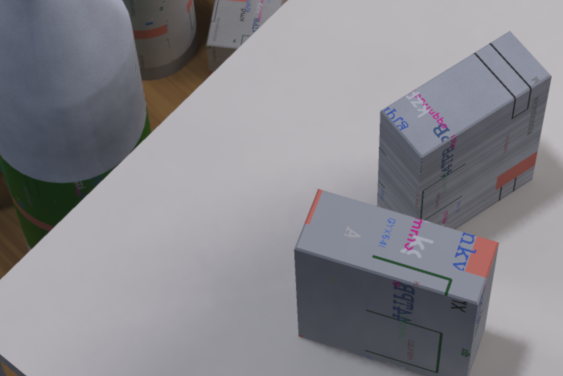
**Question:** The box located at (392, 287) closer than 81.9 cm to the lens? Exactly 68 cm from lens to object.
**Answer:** yep

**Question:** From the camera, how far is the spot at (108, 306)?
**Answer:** Depth: 76.2 cm.

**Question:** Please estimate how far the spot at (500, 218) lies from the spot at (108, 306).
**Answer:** I get 17.4 cm.

